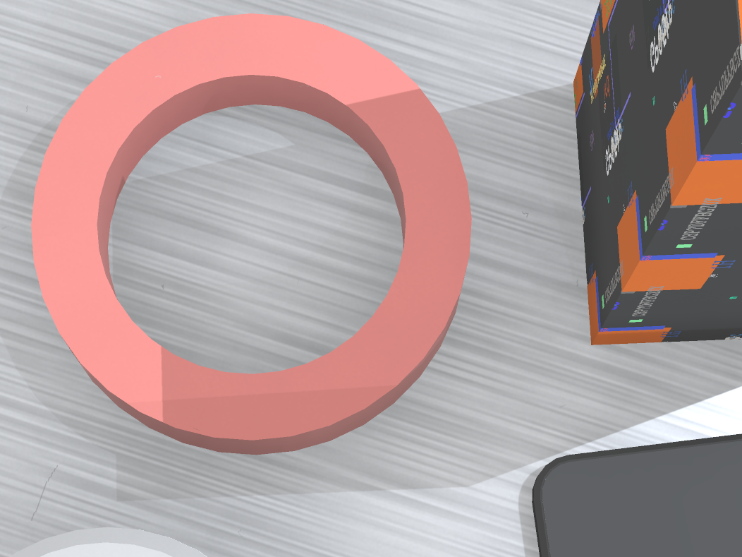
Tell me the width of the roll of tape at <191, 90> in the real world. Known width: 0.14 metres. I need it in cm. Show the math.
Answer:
True span = 14.0 cm (from the question)
No estimate is needed, so the answer is 14.0 cm.
